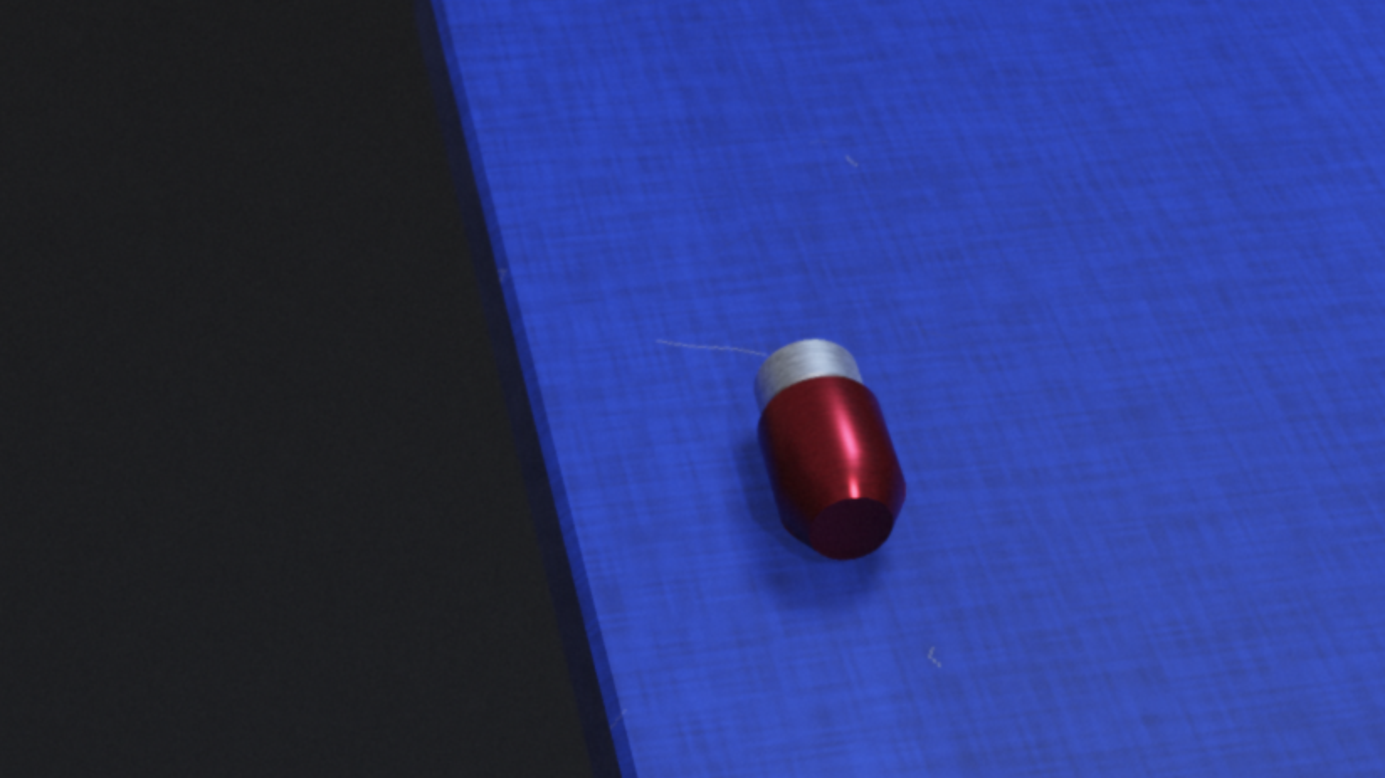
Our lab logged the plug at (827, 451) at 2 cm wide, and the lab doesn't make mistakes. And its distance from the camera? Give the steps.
Physical size ~ 2.0 cm (given)
Edges: (767, 470), (887, 430)
Size in the image = sqrt((887 - 767)**2 + (470 - 430)**2) = 126 px
Focal length ~ 2670 px
Depth = focal length * physical size / size in the image = 2670 * 2.0 / 126 = 42.4 cm
